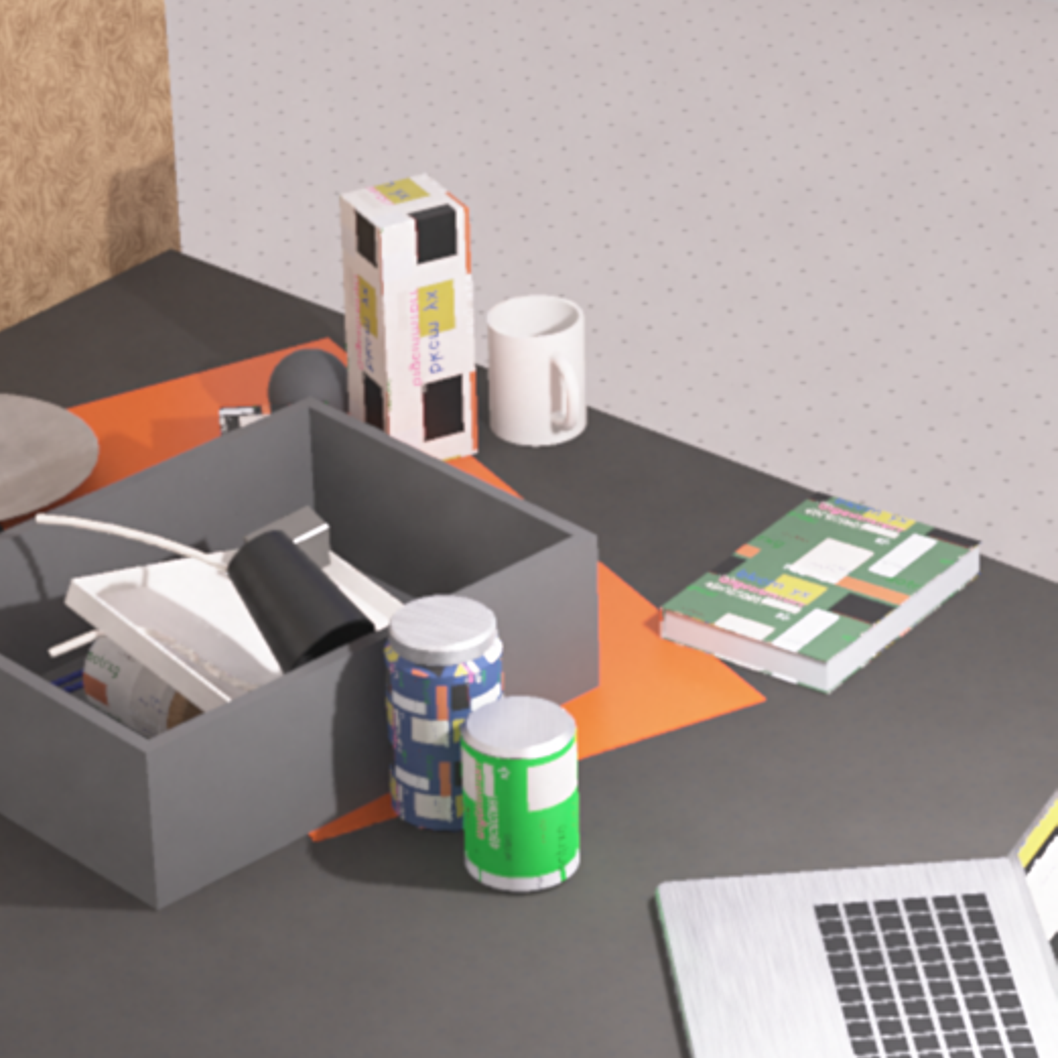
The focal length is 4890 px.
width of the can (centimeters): 7
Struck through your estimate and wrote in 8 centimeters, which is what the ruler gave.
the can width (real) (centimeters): 8
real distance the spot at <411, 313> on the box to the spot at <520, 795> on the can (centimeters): 66
